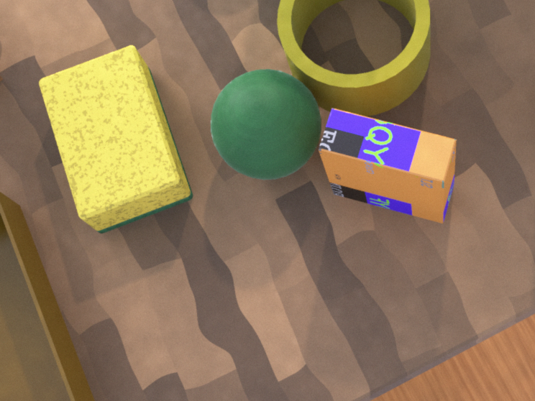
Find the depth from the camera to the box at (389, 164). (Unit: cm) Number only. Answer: 53
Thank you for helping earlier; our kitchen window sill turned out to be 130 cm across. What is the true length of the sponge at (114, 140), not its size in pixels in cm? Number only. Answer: 10
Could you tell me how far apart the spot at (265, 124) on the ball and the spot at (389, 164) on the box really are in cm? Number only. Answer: 8
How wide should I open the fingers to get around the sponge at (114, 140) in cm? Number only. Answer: 7
